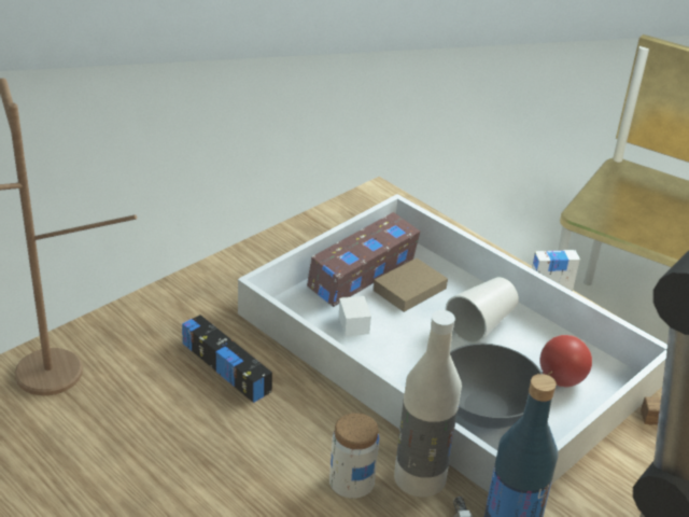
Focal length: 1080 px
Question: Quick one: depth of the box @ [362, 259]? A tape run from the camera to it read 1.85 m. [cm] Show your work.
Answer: Depth ≈ 185.0 cm (your figure)
So the depth is 185.0 cm.
